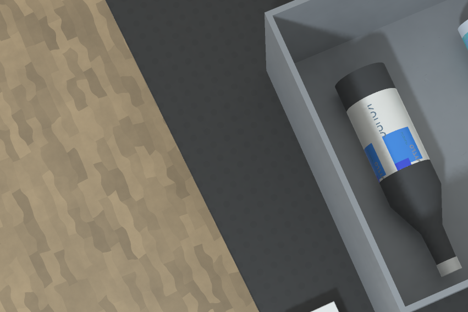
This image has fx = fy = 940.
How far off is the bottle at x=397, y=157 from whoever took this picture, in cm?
around 126 centimetres
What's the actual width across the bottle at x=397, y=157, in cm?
around 8 centimetres
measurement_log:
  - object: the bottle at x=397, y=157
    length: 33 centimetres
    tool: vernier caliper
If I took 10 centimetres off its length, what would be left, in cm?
23 centimetres
